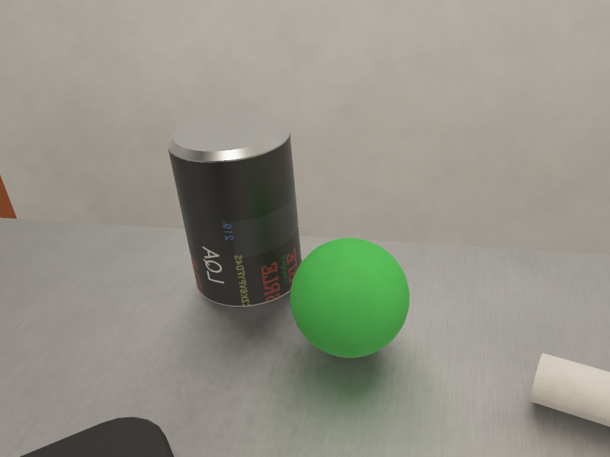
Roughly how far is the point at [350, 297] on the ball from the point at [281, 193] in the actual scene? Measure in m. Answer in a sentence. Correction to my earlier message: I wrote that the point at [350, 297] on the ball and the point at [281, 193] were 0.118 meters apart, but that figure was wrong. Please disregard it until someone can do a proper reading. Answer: The 3D distance between the point at [350, 297] on the ball and the point at [281, 193] comes to 0.088 meters.
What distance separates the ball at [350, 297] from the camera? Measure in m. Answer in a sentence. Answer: Relative to the camera, the ball at [350, 297] sits at a depth of 0.289 meters.
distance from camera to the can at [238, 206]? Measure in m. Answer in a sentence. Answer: The camera is separated from the can at [238, 206] by 0.333 meters.
